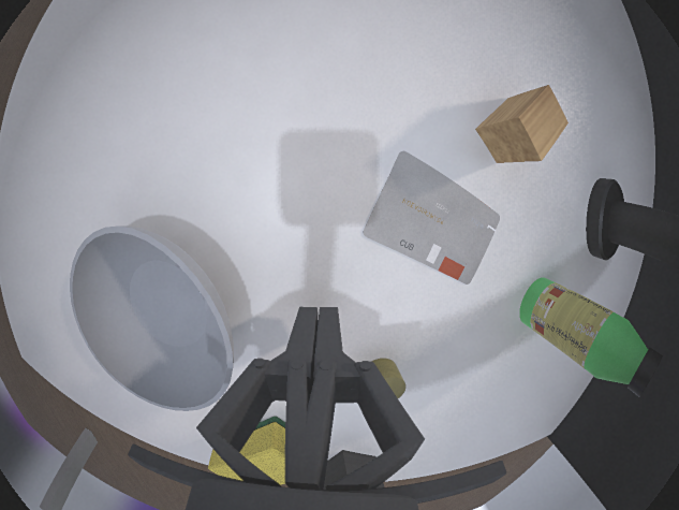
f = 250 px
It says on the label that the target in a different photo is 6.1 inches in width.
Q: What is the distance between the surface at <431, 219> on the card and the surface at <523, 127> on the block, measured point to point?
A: 3.1 inches
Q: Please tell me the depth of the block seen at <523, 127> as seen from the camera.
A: 3.6 inches
